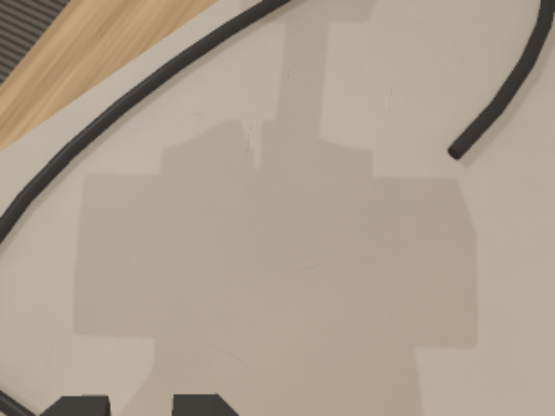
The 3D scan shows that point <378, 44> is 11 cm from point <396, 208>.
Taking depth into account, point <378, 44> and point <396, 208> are 11 cm apart.
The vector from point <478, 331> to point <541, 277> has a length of 4 cm.
